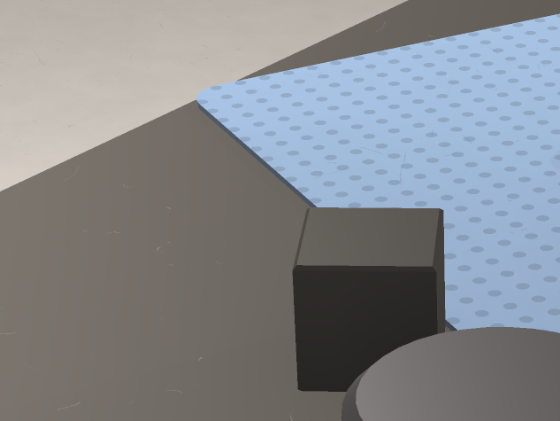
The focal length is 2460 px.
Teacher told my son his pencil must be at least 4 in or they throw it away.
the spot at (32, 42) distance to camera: 126.5 in
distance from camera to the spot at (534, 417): 25.2 in
